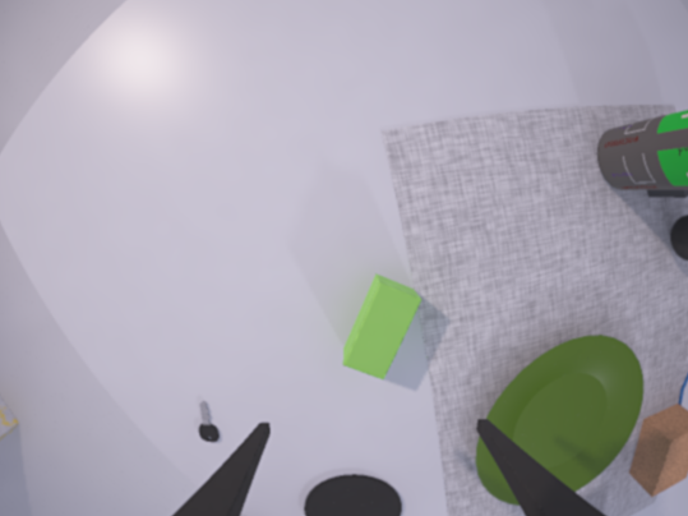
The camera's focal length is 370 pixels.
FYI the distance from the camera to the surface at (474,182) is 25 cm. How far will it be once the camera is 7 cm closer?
Going by the figure you gave, it's 18 cm.
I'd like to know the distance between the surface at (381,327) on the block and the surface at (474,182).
It comes to 12.2 cm.
